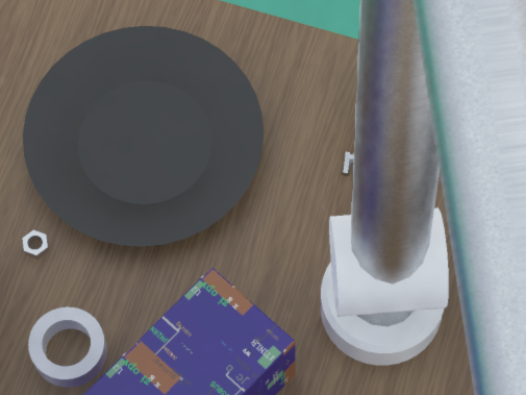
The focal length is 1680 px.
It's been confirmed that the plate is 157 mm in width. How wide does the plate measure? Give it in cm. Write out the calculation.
Actual size ≈ 15.7 cm (your figure)
There's nothing to calculate: the width is 15.7 cm.
